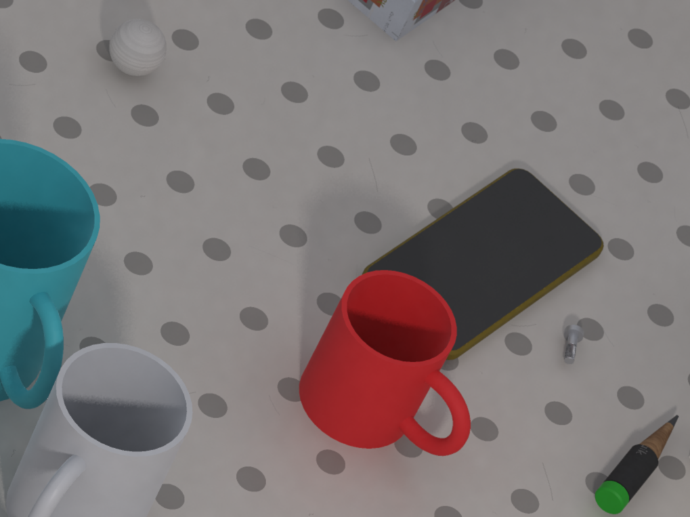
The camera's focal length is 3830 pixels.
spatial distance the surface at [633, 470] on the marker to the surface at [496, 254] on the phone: 0.5 ft
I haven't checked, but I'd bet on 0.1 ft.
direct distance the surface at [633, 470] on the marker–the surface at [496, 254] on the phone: 0.5 ft
